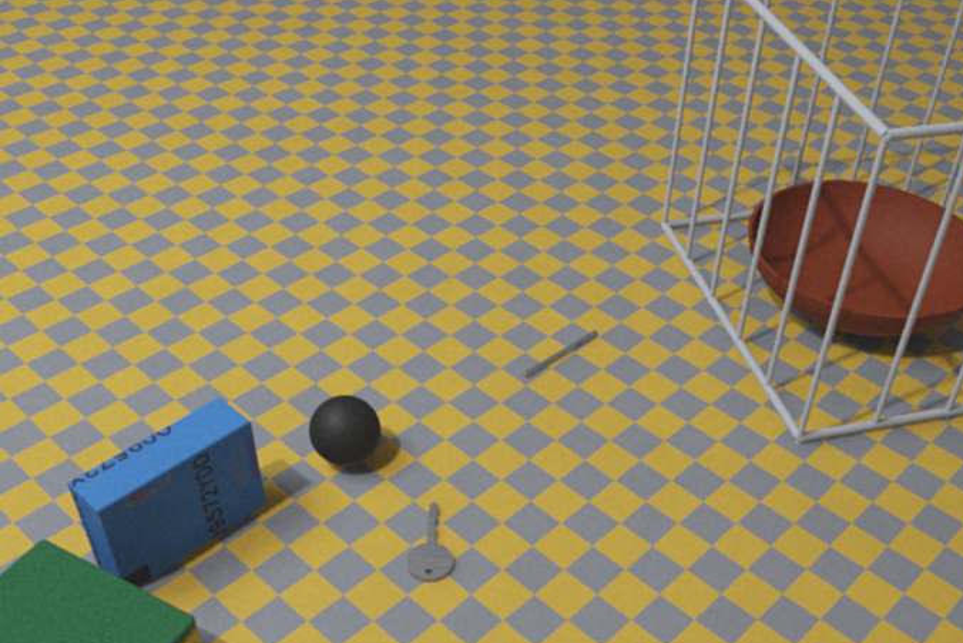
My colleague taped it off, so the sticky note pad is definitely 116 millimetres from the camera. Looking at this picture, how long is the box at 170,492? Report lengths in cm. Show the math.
Depth ≈ 58.7 cm
Endpoints: (88, 542), (256, 447)
Span in pixels = √((256 − 88)² + (542 − 447)²) = 193 px
Focal length ≈ 1090 px
Physical span = depth × span in pixels ÷ focal length = 58.7 × 193 ÷ 1090 = 10.4 cm
